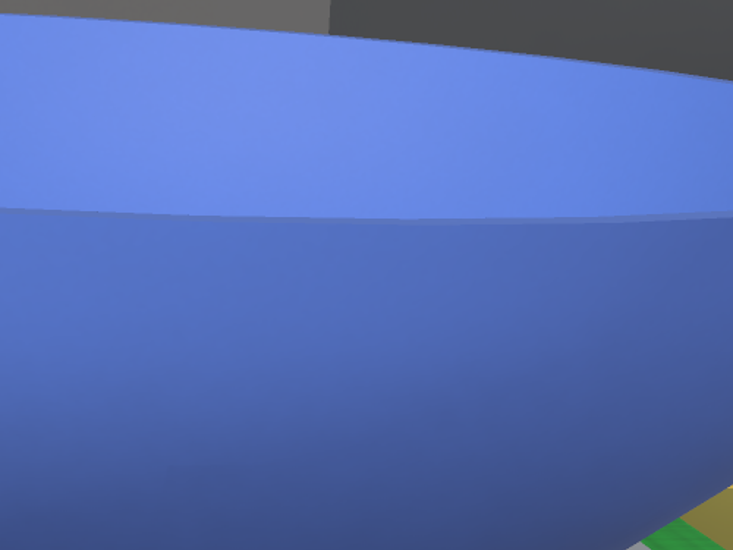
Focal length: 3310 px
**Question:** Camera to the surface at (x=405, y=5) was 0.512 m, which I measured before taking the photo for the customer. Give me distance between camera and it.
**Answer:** 0.512 m

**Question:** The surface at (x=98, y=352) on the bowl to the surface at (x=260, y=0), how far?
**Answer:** 0.259 m

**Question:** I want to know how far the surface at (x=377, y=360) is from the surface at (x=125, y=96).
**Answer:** 0.167 m

